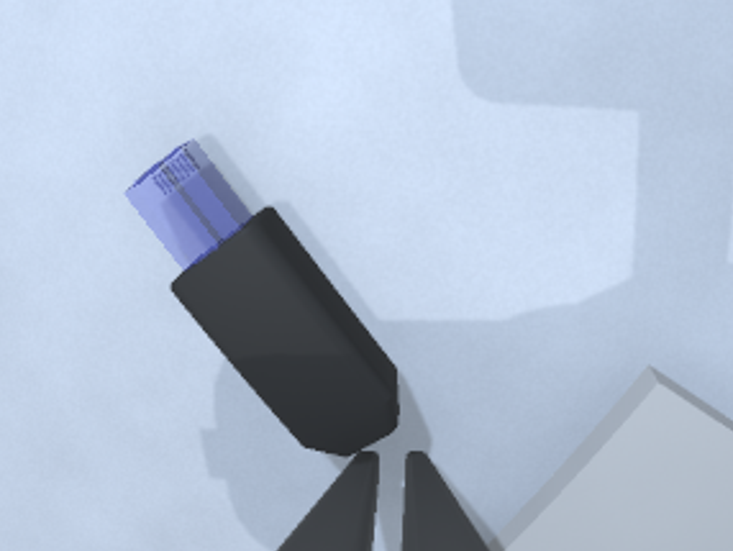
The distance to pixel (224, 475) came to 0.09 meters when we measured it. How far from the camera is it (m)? 0.09 meters
